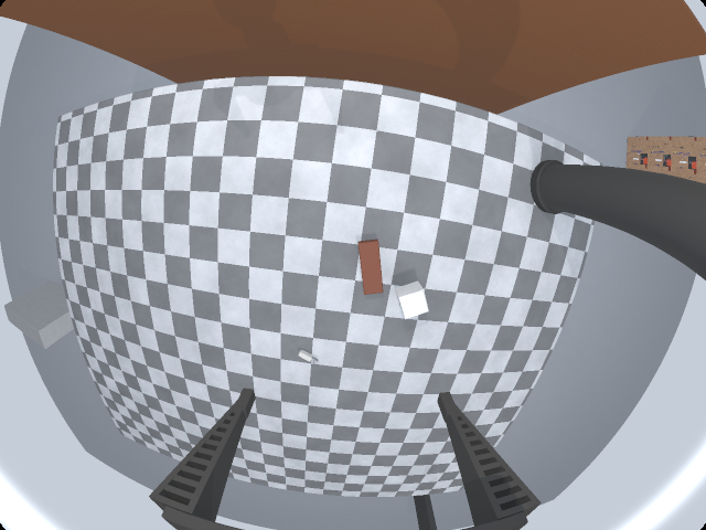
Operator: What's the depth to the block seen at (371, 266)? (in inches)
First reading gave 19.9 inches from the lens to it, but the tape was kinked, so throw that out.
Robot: 15.1 inches.
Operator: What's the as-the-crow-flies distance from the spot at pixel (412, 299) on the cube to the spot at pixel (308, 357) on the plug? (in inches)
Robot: 7.8 inches.
